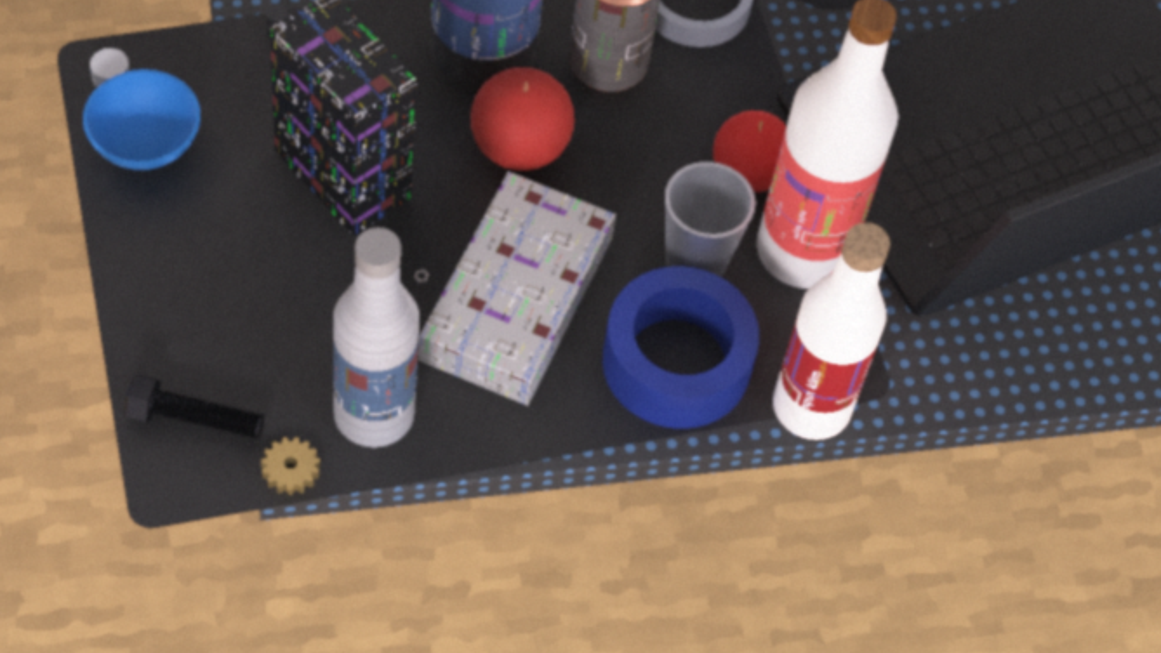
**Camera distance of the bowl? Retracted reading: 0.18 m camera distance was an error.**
~1.94 m.

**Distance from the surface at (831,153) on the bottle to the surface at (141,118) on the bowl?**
~0.56 m.

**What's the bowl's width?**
~0.09 m.

